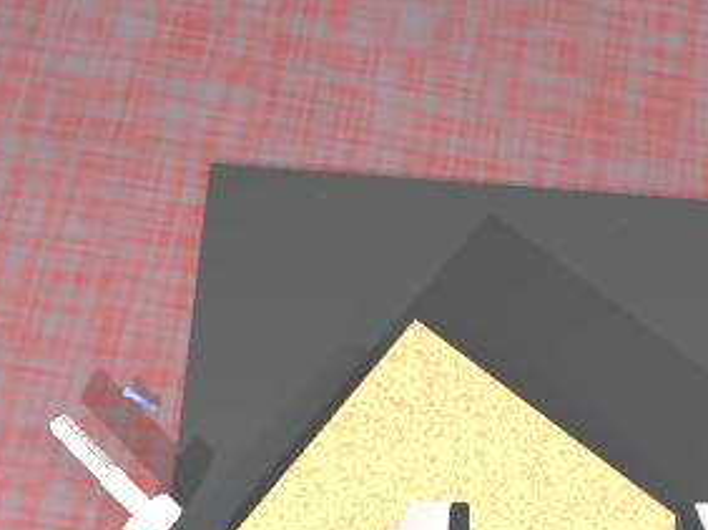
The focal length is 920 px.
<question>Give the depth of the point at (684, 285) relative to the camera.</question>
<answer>47.5 centimeters</answer>
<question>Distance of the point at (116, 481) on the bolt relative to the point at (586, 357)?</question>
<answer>23.3 centimeters</answer>
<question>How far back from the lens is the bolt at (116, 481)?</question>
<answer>42.8 centimeters</answer>
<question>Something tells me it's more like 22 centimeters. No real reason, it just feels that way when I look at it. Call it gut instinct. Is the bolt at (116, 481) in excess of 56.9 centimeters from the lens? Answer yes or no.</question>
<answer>no</answer>
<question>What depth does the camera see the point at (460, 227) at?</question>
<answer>49.2 centimeters</answer>
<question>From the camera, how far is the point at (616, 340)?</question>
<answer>46.4 centimeters</answer>
